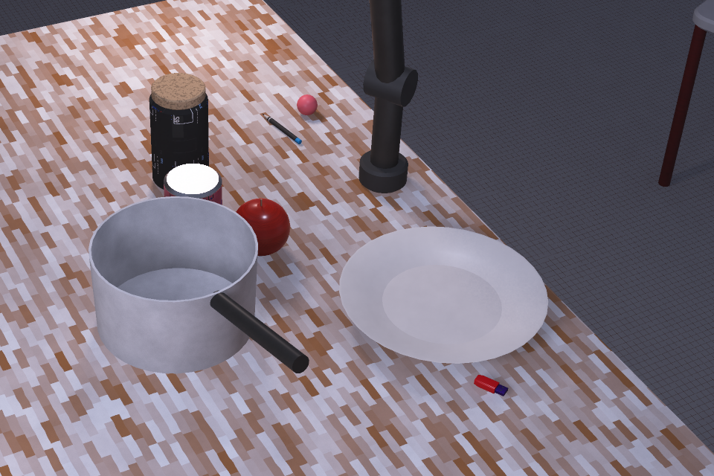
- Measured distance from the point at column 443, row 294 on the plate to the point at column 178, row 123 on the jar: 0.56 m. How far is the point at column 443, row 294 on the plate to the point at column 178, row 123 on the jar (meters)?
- 0.56 m
